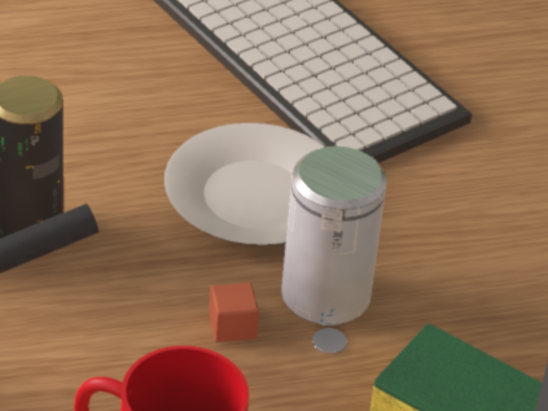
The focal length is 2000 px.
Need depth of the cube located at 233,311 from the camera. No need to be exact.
approximately 1.4 m
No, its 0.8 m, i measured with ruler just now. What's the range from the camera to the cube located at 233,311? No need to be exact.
0.8 m
